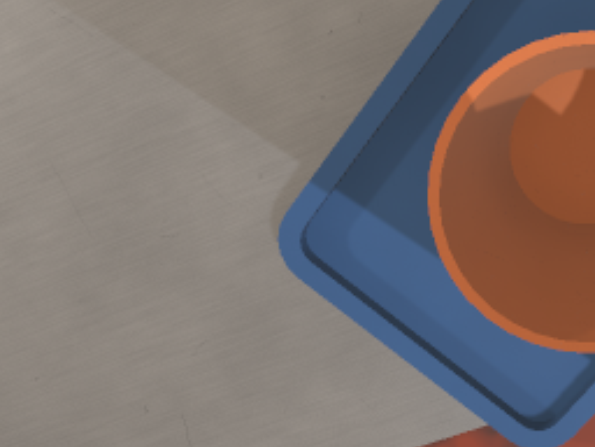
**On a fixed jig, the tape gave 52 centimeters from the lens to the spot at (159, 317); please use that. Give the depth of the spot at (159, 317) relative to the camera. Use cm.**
52

